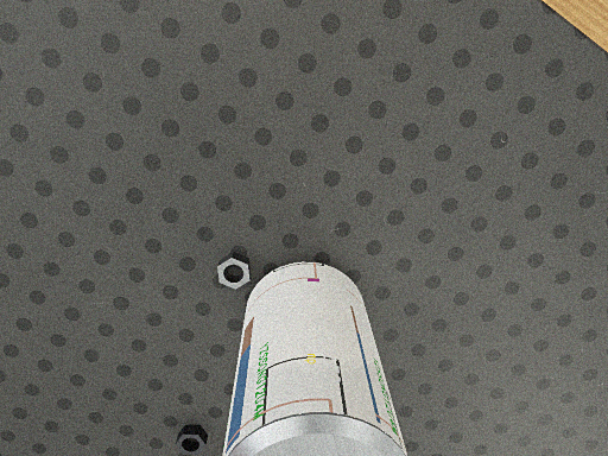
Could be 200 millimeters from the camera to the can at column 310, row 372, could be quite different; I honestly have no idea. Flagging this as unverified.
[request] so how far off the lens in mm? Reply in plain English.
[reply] Its depth is about 172 millimeters.
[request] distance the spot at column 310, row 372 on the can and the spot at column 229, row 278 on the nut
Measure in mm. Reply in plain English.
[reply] Straight line: 101 millimeters.
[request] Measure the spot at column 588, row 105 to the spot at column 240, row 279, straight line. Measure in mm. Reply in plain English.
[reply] About 195 millimeters apart.
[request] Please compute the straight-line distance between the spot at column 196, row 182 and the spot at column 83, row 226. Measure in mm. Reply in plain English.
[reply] The distance is about 64 millimeters.
